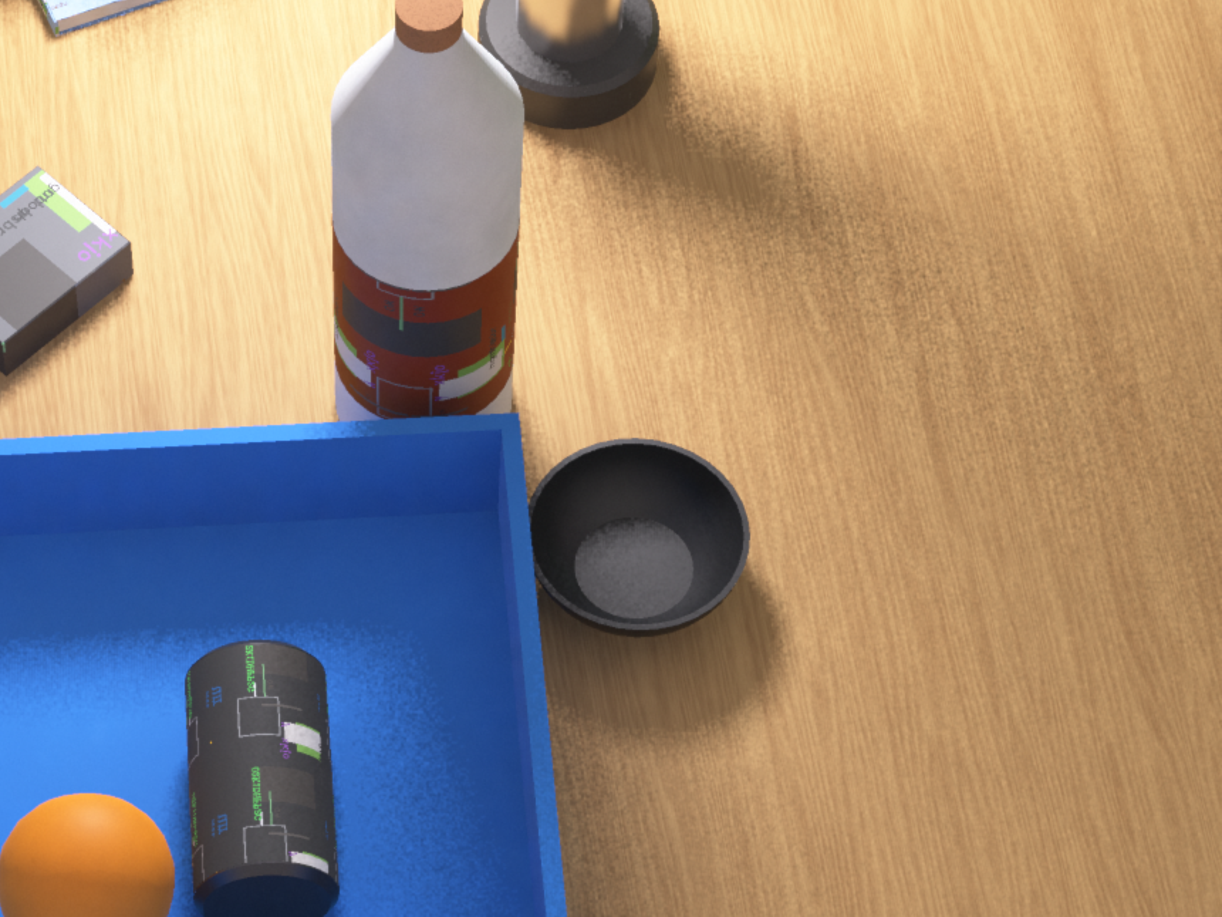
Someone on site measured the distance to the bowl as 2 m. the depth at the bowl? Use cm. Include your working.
Distance from the camera = 200.0 cm (your figure)
Answer: 200.0 cm
